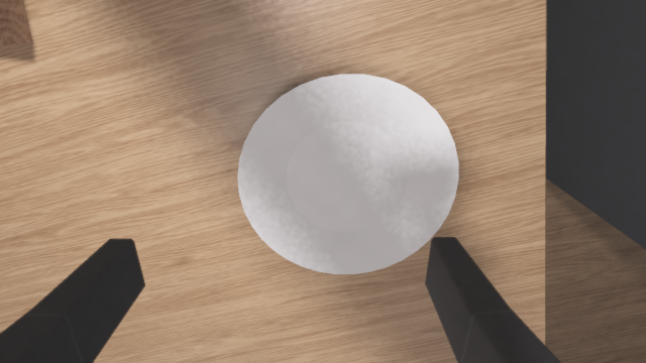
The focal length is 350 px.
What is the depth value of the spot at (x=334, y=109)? about 352mm
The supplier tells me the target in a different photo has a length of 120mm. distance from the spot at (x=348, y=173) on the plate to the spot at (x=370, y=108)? about 76mm
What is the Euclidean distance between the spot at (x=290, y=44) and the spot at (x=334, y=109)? about 74mm
